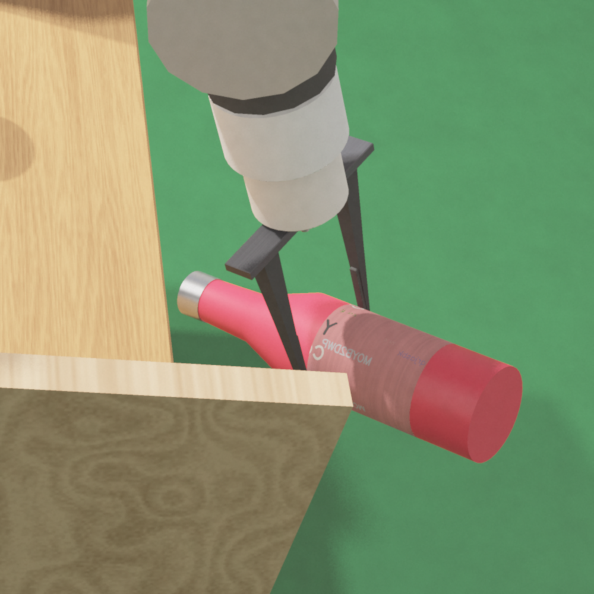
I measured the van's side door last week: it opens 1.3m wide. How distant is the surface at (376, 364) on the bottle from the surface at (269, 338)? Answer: 0.079m.
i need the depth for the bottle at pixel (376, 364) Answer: 1.049m.
